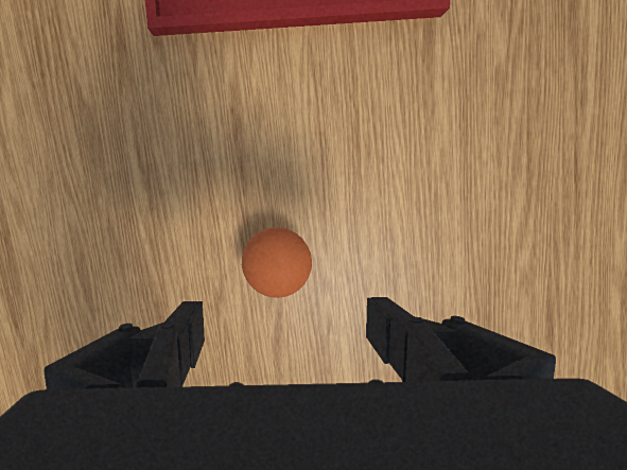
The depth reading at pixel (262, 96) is 26.4 cm.
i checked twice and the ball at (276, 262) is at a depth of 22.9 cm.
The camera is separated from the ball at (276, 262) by 22.9 cm.
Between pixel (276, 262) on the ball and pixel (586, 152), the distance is 27.1 cm.
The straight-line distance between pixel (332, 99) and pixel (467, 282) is 19.6 cm.
